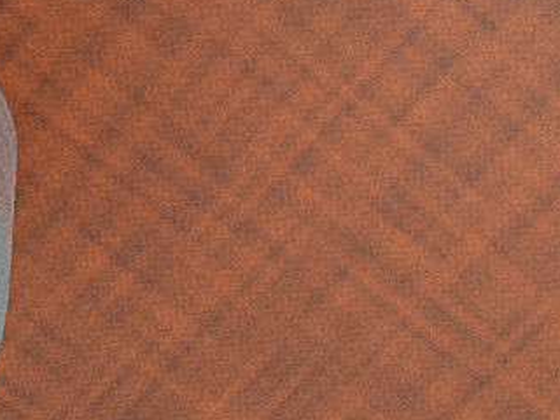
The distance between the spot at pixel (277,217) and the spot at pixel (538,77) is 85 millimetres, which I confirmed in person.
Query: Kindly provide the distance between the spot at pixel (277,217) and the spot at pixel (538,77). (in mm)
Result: 85 millimetres.
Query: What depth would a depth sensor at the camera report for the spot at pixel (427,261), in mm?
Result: About 298 millimetres.
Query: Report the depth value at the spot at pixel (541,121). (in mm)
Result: About 287 millimetres.
